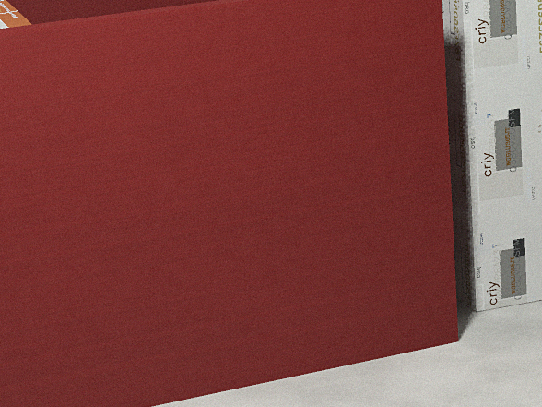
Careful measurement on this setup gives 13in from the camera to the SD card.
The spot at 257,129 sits 41in from the camera.
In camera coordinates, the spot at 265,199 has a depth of 41in.
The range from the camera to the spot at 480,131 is 45in.
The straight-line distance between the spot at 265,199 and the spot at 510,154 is 7in.
